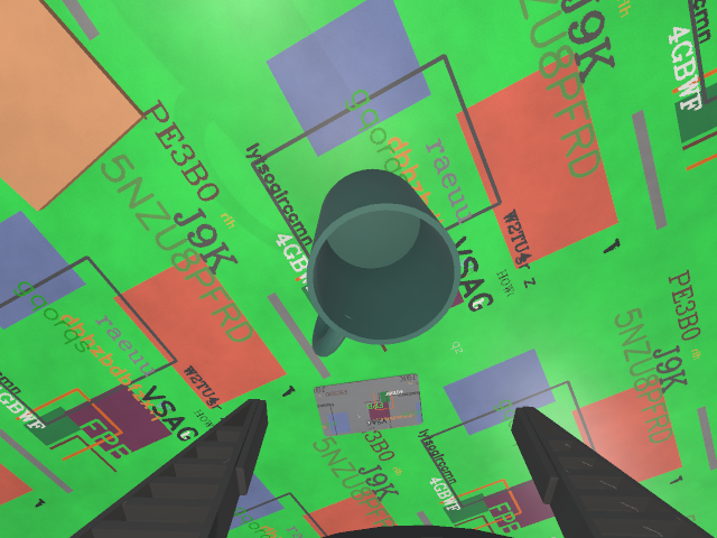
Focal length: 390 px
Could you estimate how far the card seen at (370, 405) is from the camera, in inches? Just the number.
12.9
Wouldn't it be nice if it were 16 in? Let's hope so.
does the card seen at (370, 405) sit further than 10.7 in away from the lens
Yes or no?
yes
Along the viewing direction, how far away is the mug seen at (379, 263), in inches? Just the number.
10.8
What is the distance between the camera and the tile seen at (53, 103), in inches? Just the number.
9
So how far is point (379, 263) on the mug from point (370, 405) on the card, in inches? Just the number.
5.1
